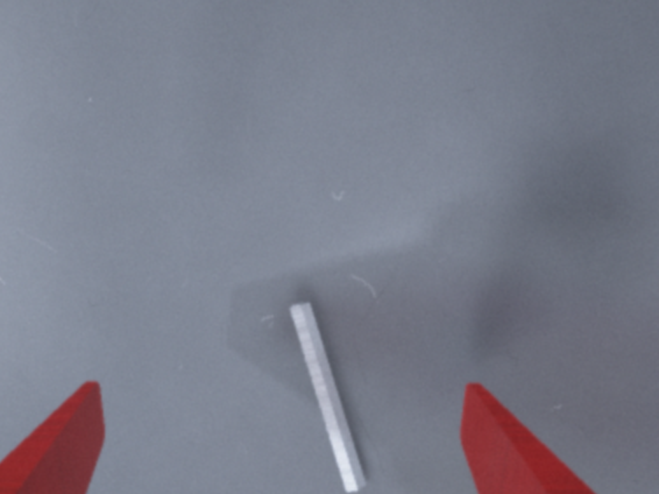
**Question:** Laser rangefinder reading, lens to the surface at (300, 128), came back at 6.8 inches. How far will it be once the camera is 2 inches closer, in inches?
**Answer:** 4.8

